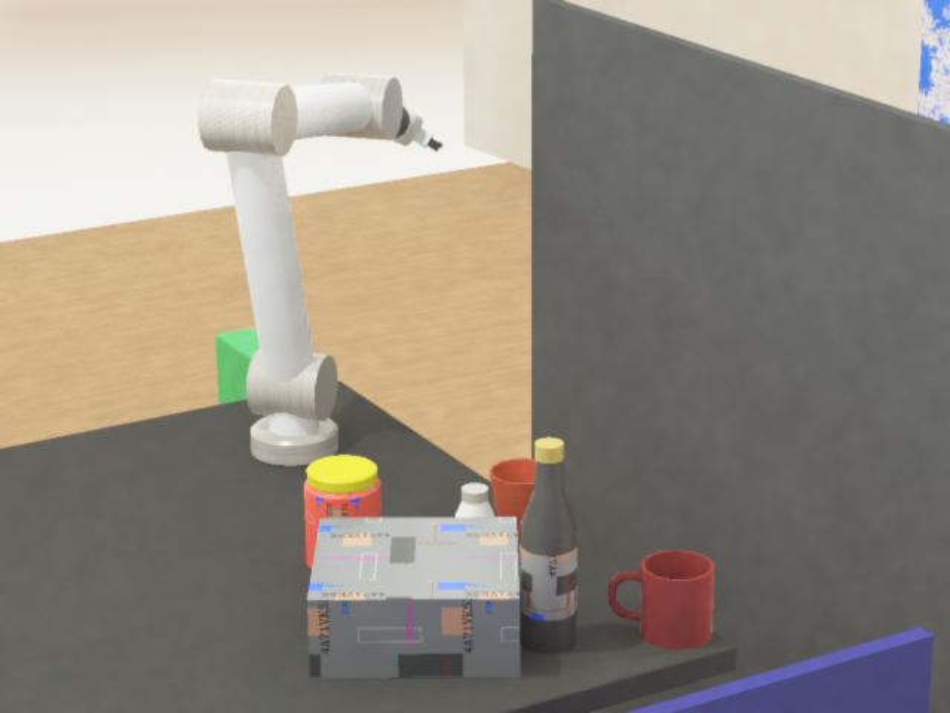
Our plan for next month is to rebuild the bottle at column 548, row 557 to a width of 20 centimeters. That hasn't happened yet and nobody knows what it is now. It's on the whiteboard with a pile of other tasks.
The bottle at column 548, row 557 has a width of 6 centimeters.
